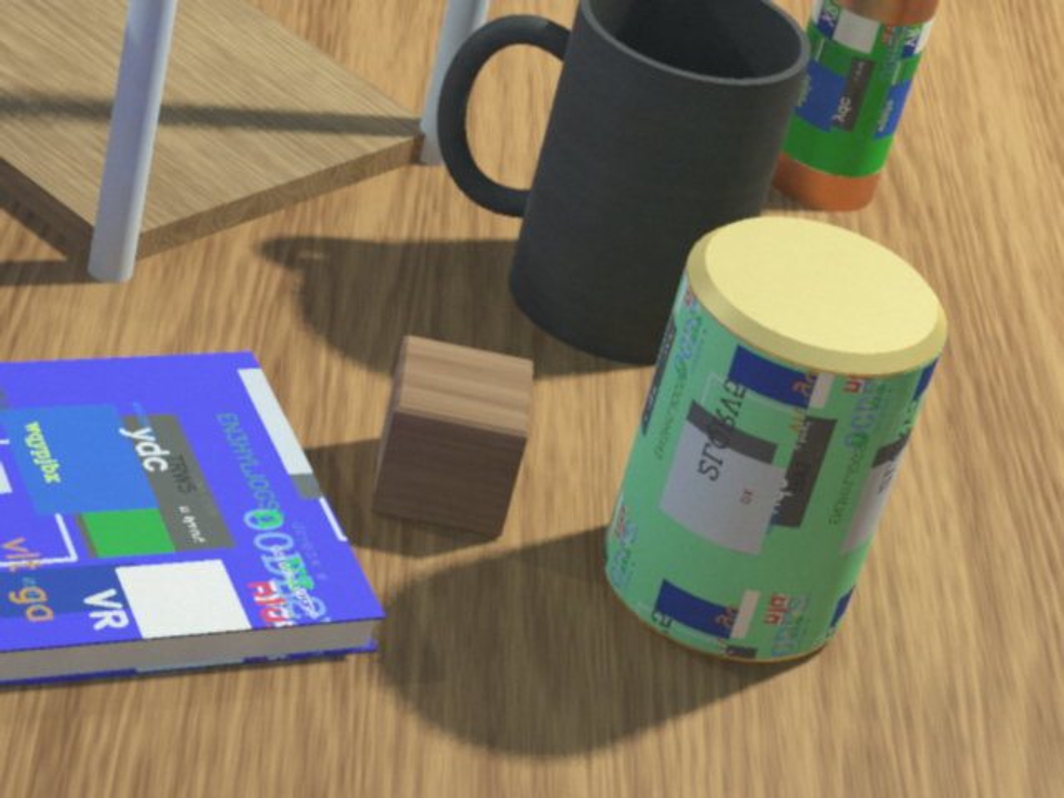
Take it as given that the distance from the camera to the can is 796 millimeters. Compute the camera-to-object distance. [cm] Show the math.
Depth = 79.6 cm (from the question)
No estimate is needed, so the answer is 79.6 cm.
